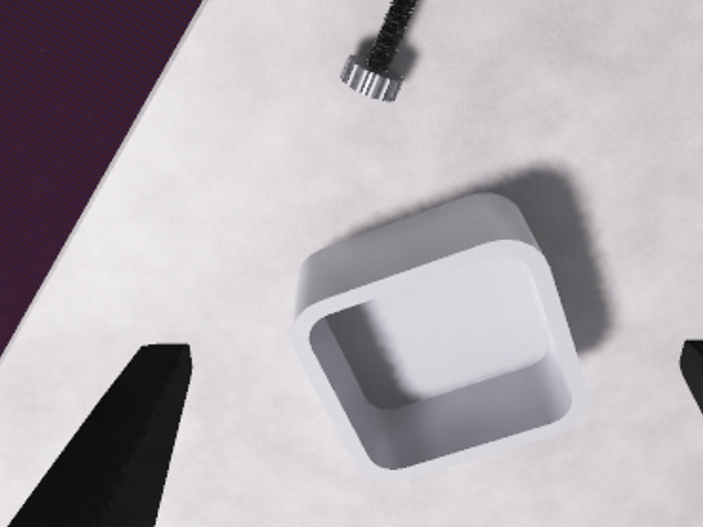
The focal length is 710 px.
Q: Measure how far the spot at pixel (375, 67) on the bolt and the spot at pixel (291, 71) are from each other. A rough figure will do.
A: 0.04m
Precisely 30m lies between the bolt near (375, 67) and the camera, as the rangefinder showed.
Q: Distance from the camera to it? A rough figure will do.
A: 30m can't be right. It looks like about 0.28m.
